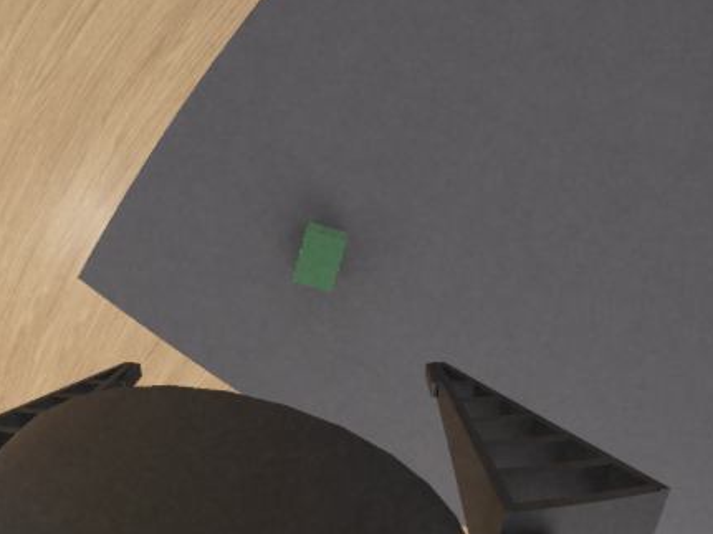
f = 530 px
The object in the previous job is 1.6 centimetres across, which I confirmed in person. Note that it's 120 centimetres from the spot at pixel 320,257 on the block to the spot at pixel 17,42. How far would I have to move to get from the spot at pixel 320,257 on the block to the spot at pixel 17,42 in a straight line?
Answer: 120 centimetres.
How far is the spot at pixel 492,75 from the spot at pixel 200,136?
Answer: 24.2 centimetres.
